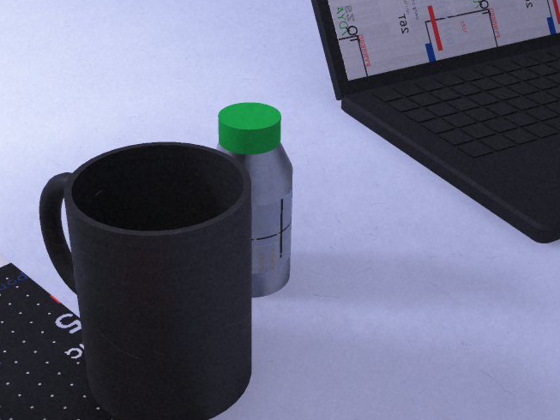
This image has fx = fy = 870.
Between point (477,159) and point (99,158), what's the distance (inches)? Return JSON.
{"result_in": 10.8}
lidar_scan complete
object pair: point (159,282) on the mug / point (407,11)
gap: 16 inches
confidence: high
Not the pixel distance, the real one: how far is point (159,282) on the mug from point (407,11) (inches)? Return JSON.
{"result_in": 16}
